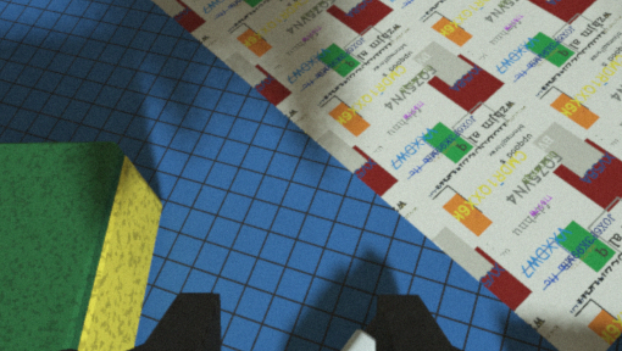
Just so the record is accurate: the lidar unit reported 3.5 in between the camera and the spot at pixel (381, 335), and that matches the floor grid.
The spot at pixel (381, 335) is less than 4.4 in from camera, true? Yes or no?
Yes.
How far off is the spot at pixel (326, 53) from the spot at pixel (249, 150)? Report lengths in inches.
Around 1.4 in.
